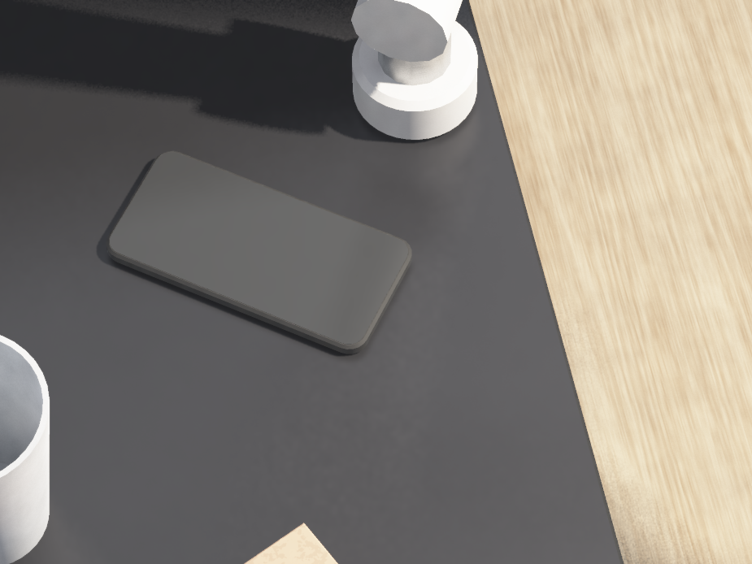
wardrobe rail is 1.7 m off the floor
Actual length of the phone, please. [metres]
0.15
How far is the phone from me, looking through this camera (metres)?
1.47
